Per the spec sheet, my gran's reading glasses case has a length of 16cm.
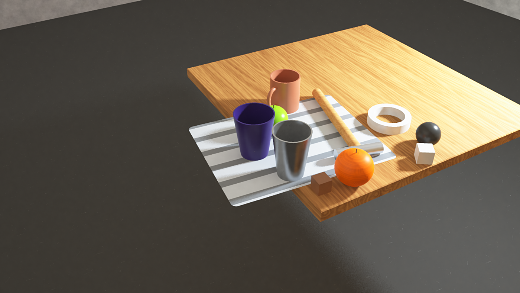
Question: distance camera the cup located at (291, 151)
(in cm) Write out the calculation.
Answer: Real span ≈ 12.8 cm
Endpoints: (290, 119), (298, 180)
Span in pixels = √((298 − 290)² + (180 − 119)²) = 62 px
Focal length ≈ 480 px
Distance from the camera = focal length × real span ÷ span in pixels = 480 × 12.8 ÷ 62 = 99.1 cm
